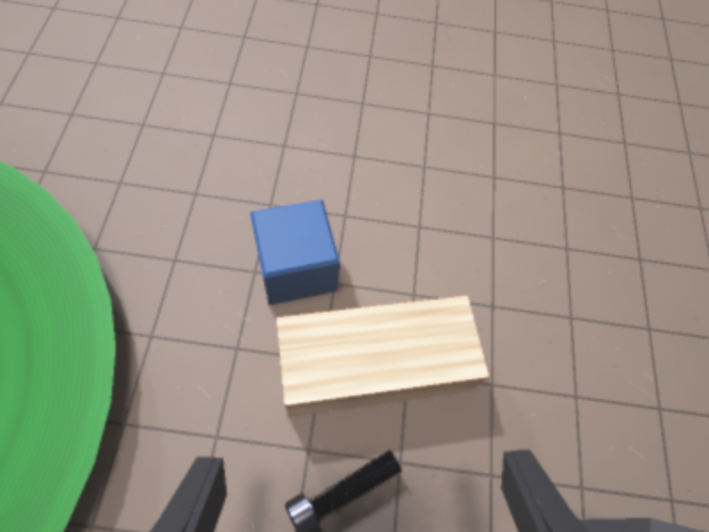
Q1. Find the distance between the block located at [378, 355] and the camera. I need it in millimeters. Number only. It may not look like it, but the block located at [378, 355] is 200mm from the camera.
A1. 200

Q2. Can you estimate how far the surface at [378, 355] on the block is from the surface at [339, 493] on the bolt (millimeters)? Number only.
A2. 52

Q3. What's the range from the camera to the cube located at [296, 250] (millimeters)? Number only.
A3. 210

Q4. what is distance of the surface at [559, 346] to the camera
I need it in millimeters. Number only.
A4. 233

